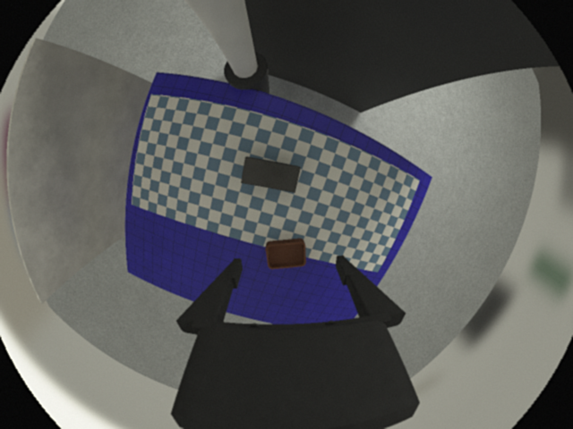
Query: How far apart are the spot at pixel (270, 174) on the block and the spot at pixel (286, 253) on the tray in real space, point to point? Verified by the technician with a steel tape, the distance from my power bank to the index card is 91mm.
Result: 191mm
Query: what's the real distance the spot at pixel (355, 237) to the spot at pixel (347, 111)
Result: 972mm
